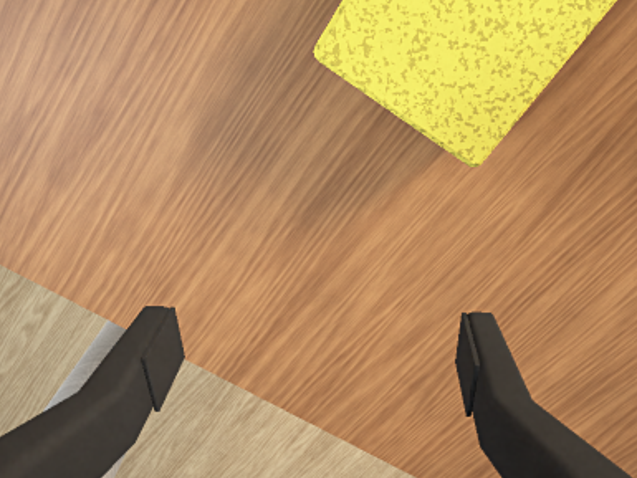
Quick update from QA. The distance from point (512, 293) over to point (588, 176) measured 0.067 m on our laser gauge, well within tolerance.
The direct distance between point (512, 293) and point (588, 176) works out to 0.067 m.
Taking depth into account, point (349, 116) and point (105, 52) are 0.097 m apart.
